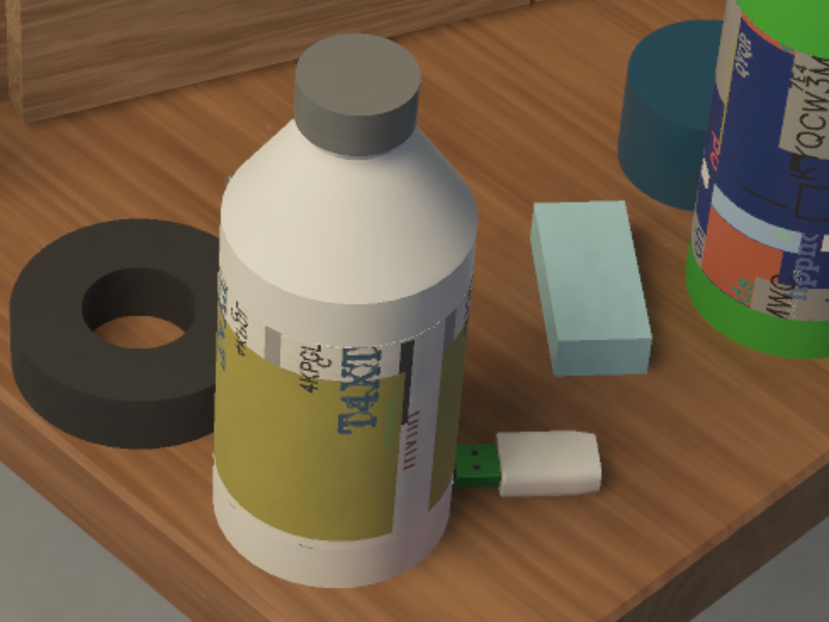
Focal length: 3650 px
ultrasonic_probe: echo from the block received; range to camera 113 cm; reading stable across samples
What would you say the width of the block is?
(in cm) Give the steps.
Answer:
Distance = 113.0 cm (given)
Edges: (540, 297), (639, 280)
Apparent size = sqrt((639 - 540)**2 + (297 - 280)**2) = 100 px
Physical size = distance * apparent size / focal length = 113.0 * 100 / 3650 = 3.1 cm
